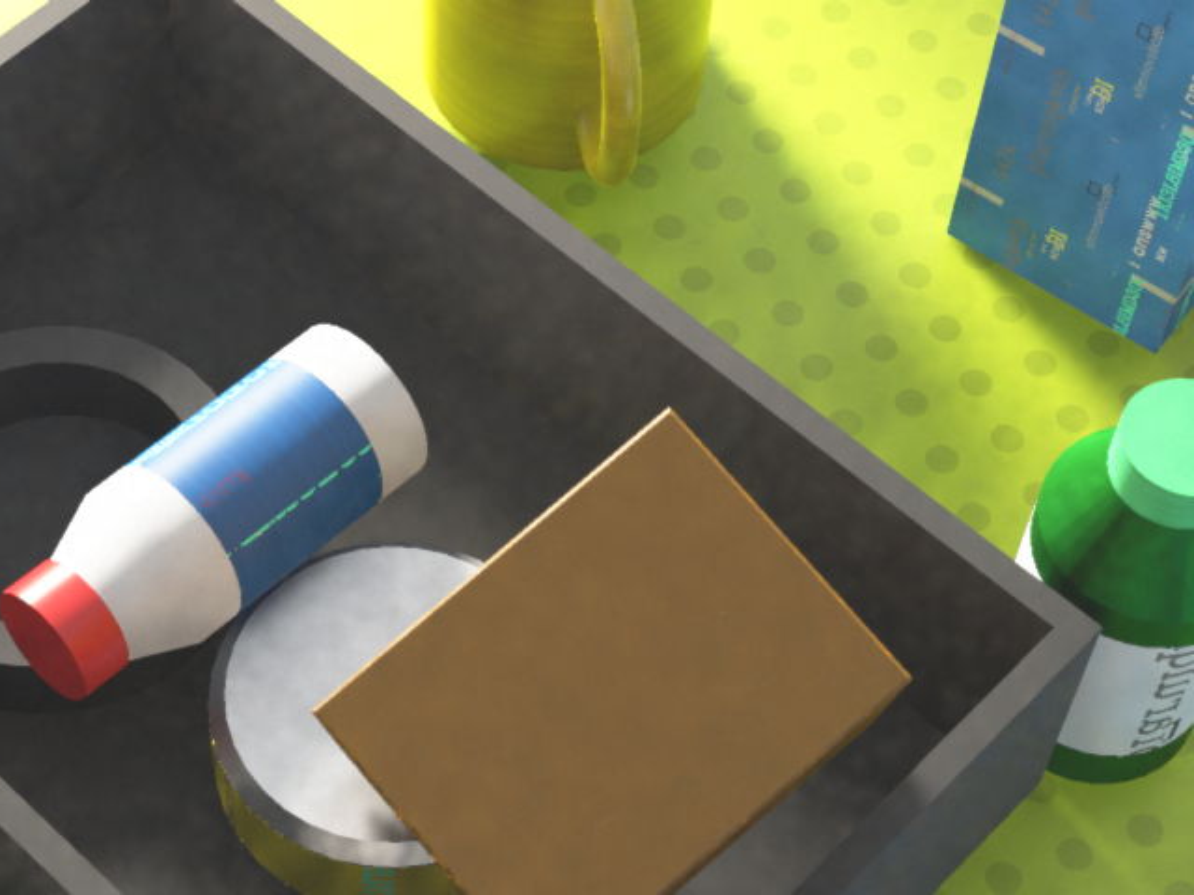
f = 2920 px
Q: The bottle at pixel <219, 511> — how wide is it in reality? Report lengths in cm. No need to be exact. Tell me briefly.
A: Measured across, the bottle at pixel <219, 511> comes to 4 cm.
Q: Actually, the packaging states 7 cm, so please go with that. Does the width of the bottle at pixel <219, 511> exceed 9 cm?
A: Nope
